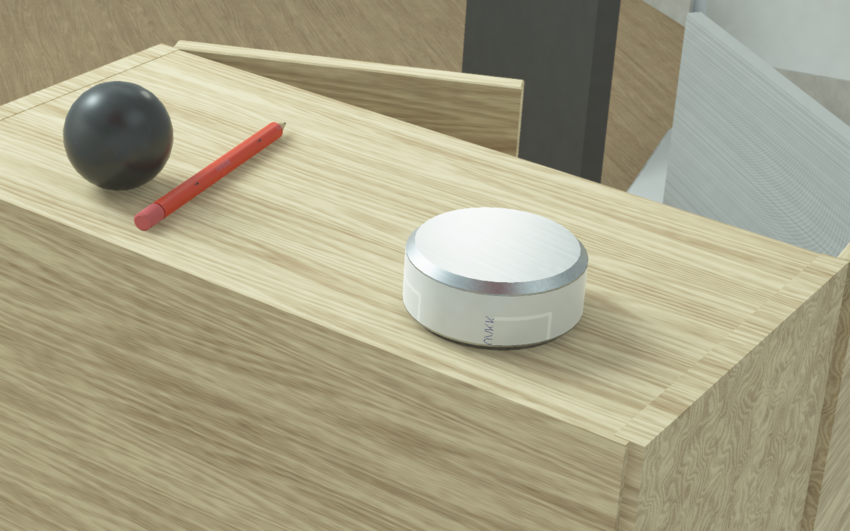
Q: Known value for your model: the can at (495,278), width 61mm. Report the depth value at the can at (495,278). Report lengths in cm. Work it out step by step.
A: Actual span ≈ 6.1 cm (from the question)
Opposite edges: (404, 269), (584, 288)
Span in the image = √((584 - 404)² + (288 - 269)²) = 181 px
Focal length ≈ 1820 px
Distance from the camera = focal length · actual span / span in the image = 1820 · 6.1 / 181 = 61.3 cm
